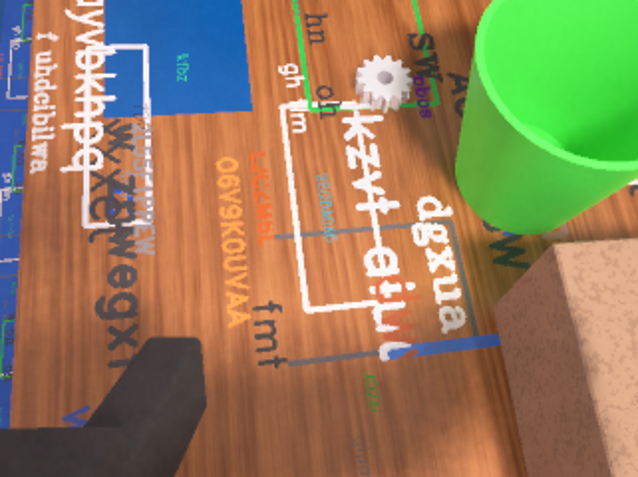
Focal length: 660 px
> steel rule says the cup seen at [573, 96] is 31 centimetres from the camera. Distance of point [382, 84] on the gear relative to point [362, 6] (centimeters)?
6.1 centimetres
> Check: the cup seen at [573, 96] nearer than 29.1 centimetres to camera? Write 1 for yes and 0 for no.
0
